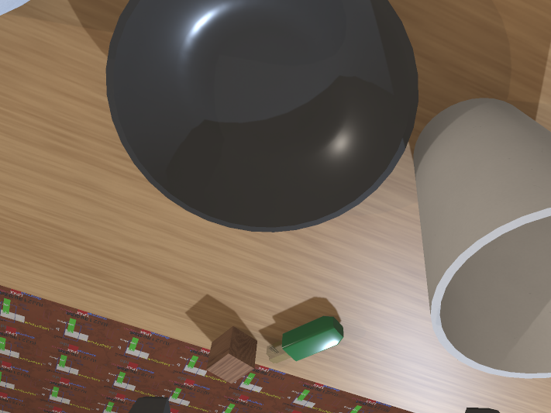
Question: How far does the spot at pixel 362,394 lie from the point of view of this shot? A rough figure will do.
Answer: approx. 36 cm

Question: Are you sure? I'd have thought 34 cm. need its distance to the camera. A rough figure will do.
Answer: approx. 36 cm

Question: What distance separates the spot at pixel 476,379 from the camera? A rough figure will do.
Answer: approx. 34 cm

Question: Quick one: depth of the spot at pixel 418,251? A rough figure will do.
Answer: approx. 27 cm

